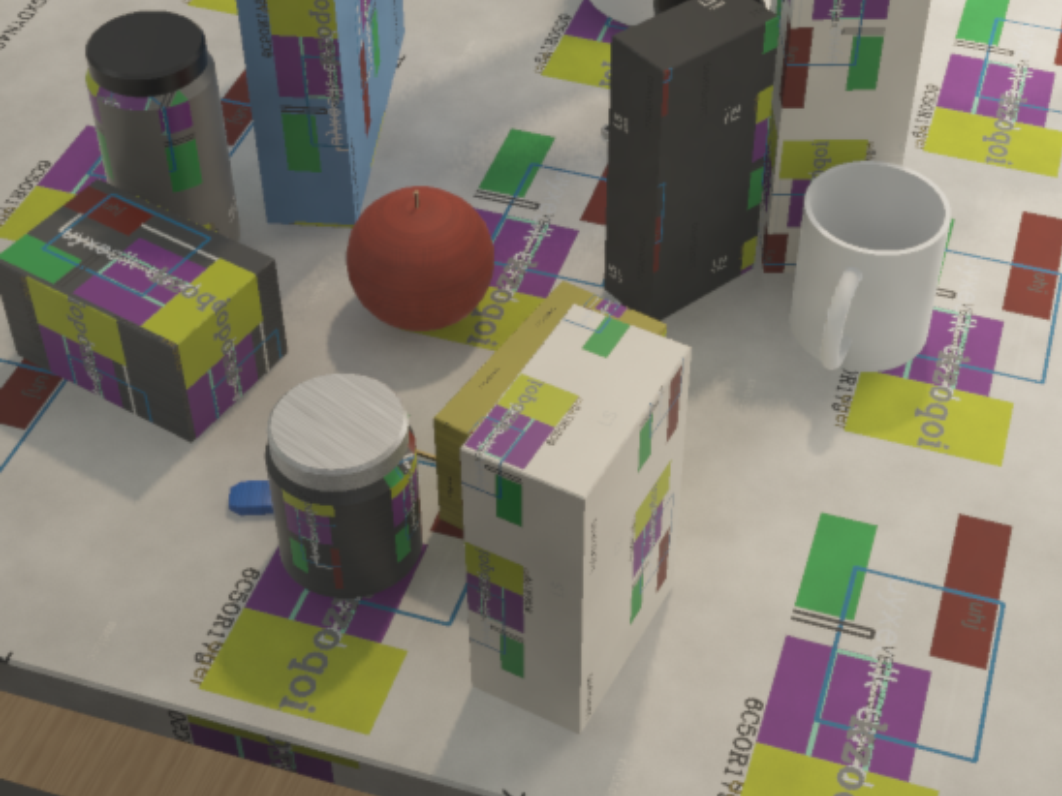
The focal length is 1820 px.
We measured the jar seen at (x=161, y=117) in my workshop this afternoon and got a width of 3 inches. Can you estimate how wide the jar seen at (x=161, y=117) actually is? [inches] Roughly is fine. Based on your figure, 3 inches.
